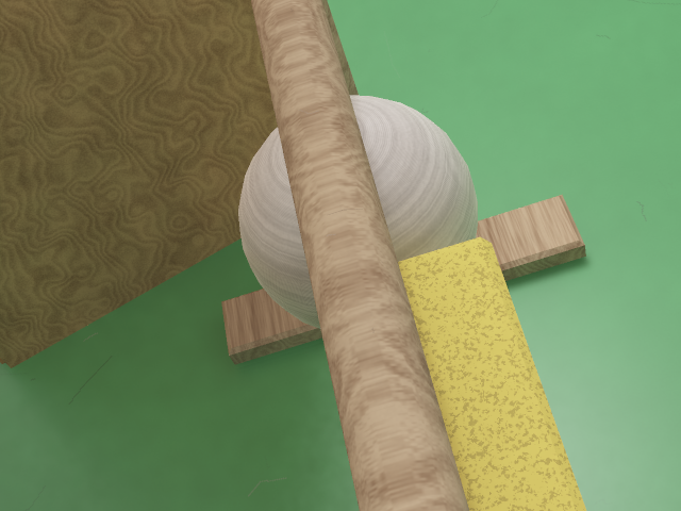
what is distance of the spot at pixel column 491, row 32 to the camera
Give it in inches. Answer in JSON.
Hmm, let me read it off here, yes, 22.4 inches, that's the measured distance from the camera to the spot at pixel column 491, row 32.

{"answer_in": 22.4}

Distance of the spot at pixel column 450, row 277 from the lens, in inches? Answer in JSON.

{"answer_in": 9.5}

